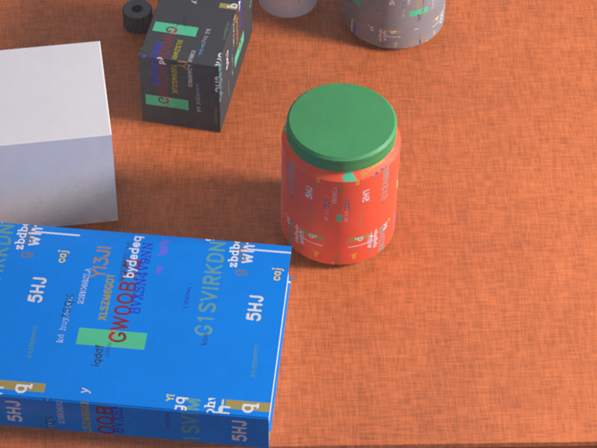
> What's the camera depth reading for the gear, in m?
1.74 m
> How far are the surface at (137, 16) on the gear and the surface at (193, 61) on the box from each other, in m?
0.14 m
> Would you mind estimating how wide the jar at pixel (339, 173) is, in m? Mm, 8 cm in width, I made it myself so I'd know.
0.08 m
